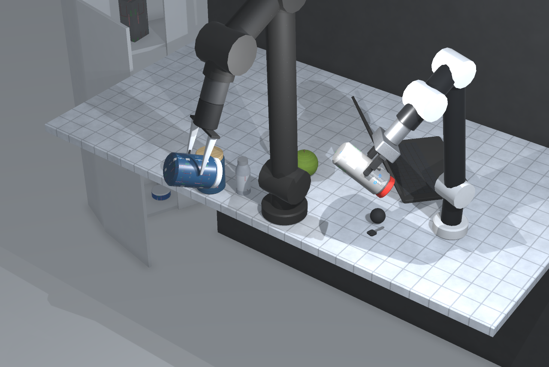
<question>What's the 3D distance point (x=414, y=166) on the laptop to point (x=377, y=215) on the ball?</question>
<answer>0.3 metres.</answer>
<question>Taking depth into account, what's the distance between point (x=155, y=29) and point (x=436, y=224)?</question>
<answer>1.8 metres.</answer>
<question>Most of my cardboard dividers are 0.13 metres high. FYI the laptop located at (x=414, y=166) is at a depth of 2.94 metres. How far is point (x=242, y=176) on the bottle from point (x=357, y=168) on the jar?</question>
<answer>0.52 metres.</answer>
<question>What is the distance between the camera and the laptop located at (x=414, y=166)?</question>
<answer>2.94 metres.</answer>
